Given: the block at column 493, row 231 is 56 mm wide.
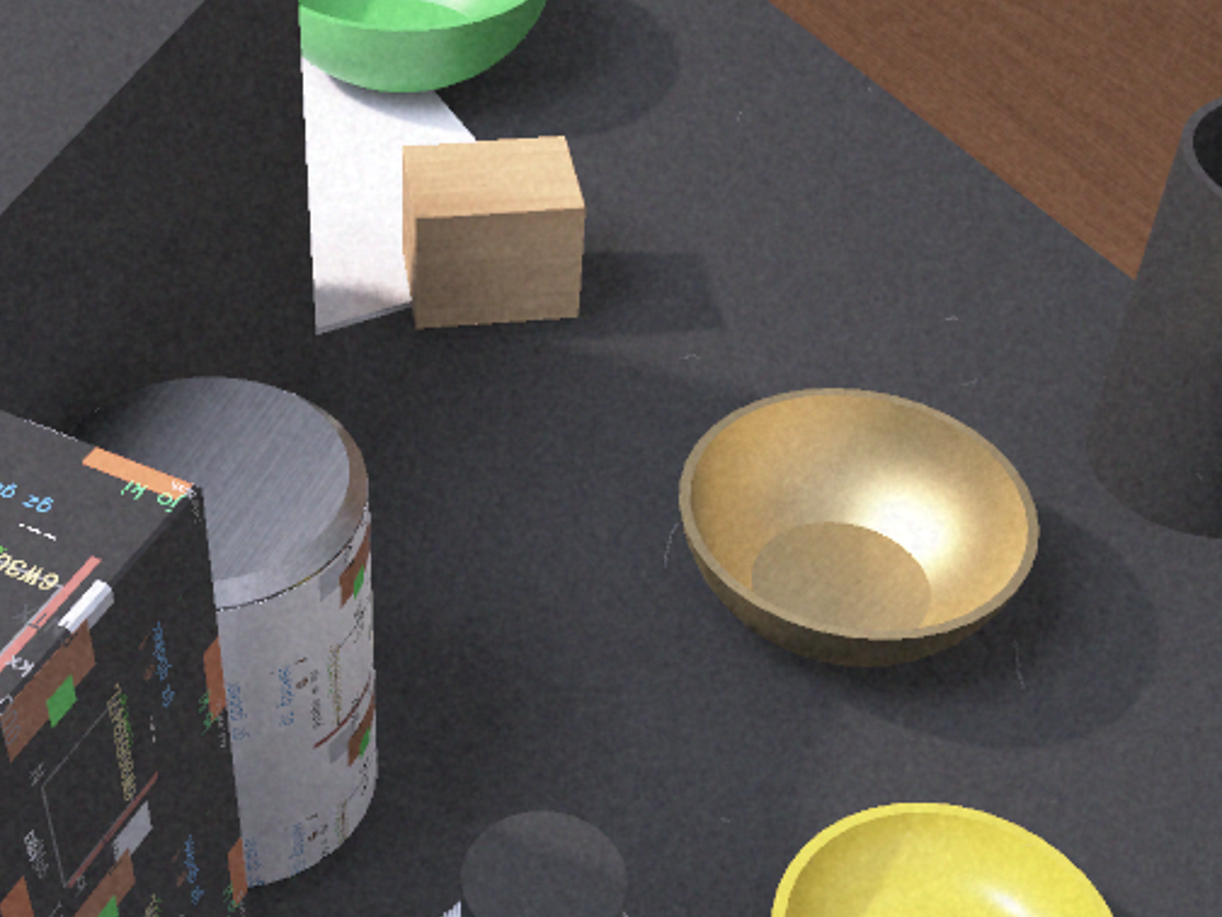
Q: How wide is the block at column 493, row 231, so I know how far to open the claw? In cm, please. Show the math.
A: Real size = 5.6 cm (given)
No estimate is needed, so the answer is 5.6 cm.
